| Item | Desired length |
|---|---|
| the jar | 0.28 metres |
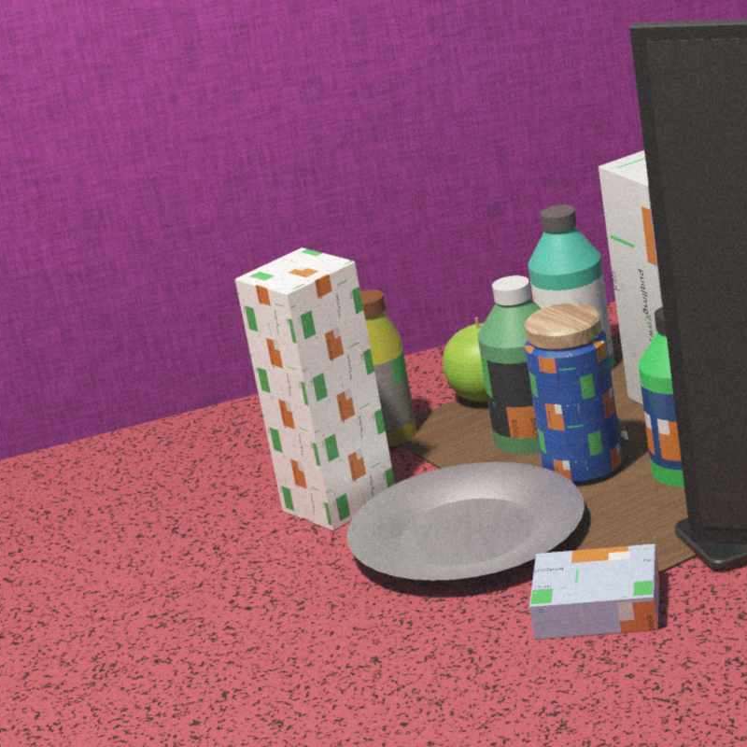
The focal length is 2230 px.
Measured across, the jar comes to 0.06 metres.
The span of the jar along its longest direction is 0.14 metres.
